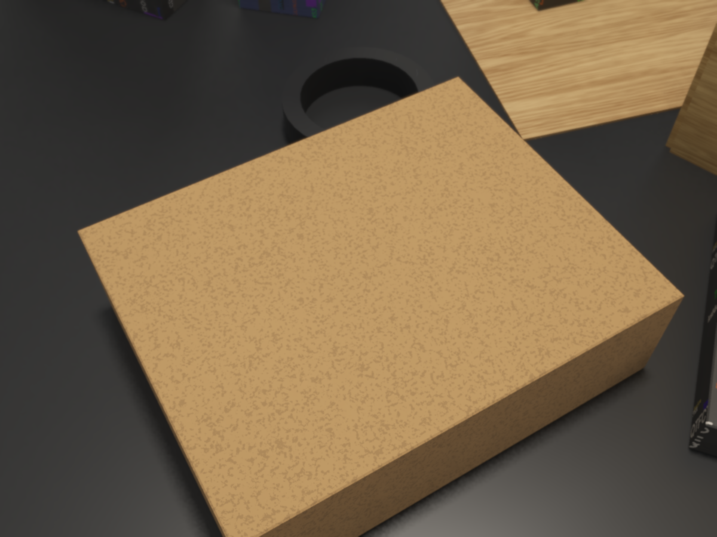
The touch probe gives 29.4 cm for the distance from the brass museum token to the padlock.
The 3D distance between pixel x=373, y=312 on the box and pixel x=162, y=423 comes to 12.6 cm.
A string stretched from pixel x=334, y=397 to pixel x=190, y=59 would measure 33.2 cm.
